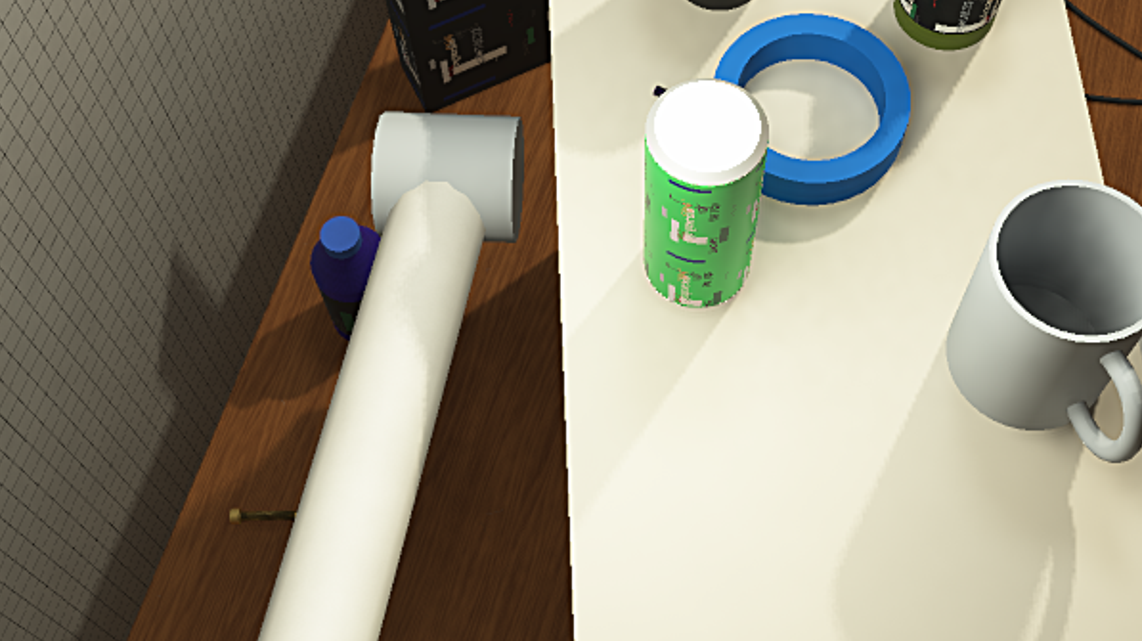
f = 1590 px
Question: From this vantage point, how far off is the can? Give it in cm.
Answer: 67.3 cm

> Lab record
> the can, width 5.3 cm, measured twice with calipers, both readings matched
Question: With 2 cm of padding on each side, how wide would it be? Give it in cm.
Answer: 9.3 cm

